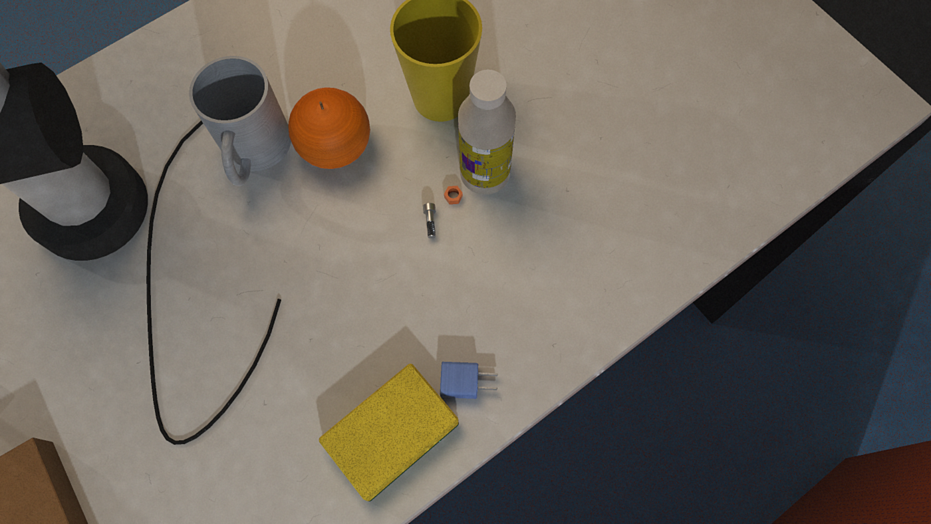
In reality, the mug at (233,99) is 6.8 cm wide.
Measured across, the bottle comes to 4.8 cm.
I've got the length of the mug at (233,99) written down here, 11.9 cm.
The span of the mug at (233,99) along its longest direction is 11.9 cm.
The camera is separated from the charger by 69.2 cm.
